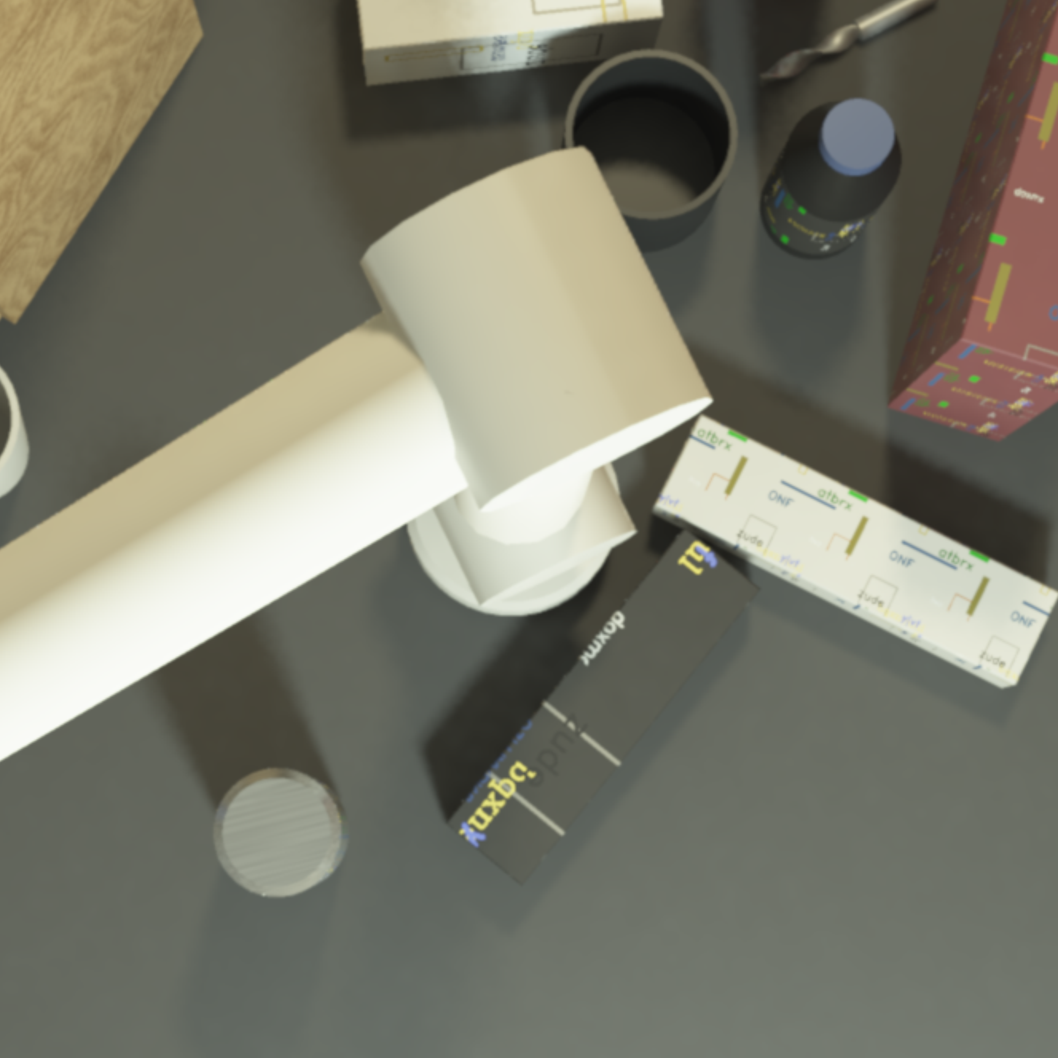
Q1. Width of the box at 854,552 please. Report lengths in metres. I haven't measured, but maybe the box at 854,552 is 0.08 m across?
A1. 0.05

